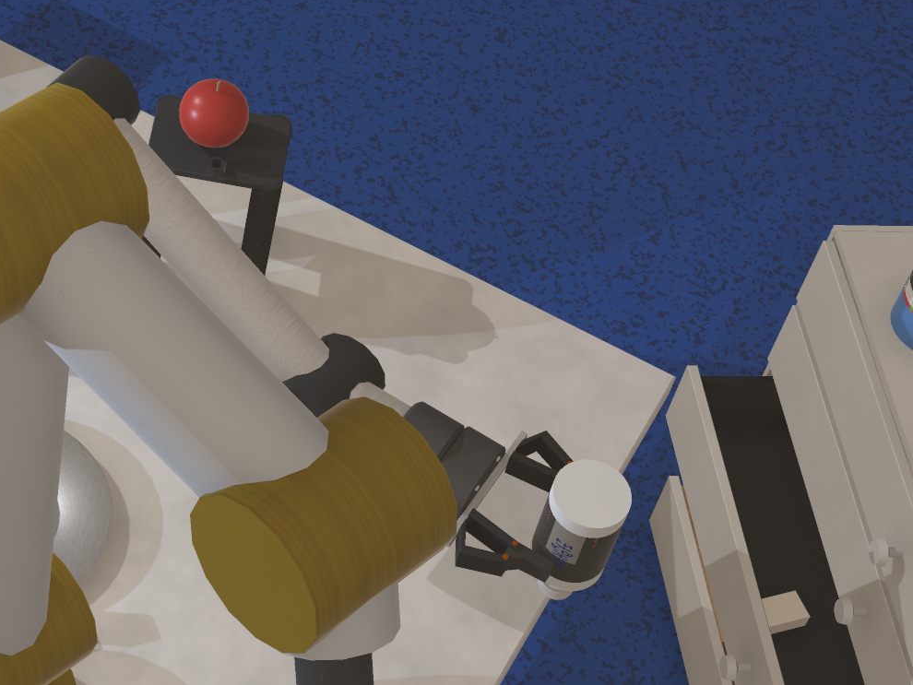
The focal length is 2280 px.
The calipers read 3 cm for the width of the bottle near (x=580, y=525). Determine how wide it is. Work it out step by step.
Physical span ≈ 3.0 cm (as stated)
There's nothing to calculate: the width is 3.0 cm.
